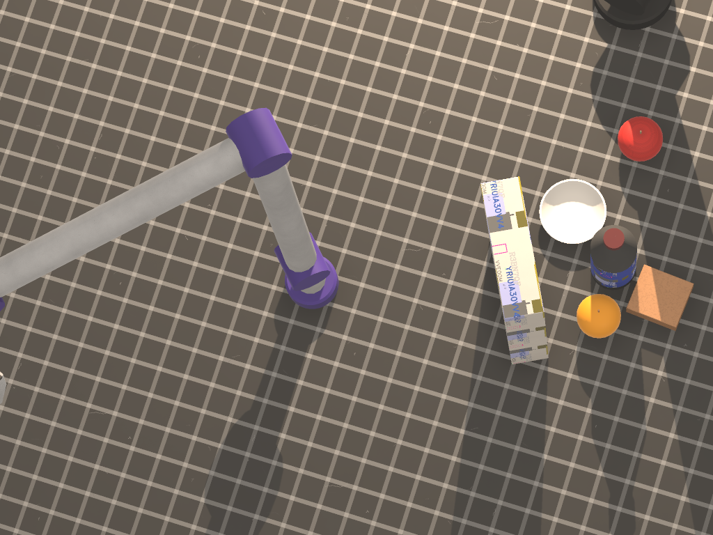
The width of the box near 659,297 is 8 centimeters.
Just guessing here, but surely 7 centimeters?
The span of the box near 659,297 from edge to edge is 8 centimeters.
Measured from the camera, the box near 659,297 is 387 centimeters away.
